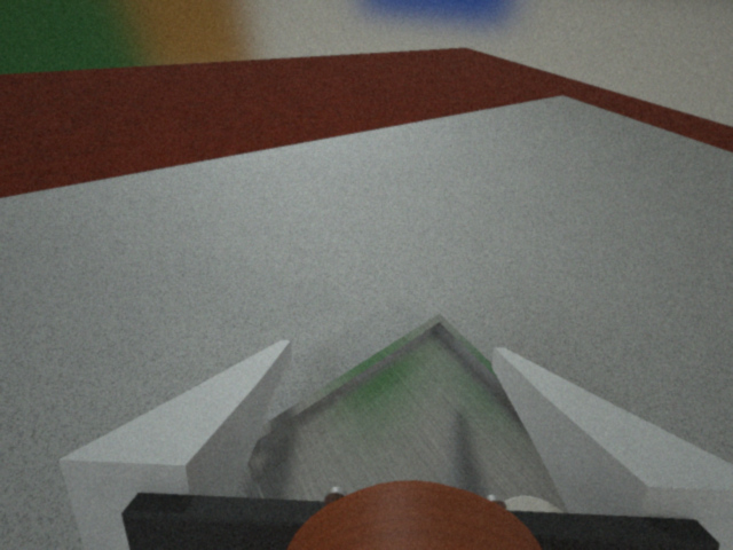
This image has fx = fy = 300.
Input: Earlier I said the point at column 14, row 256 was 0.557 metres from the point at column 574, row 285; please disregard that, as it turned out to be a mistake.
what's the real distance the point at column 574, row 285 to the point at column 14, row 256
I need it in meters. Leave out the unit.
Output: 0.461
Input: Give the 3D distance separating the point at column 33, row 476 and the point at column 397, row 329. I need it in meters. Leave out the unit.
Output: 0.205
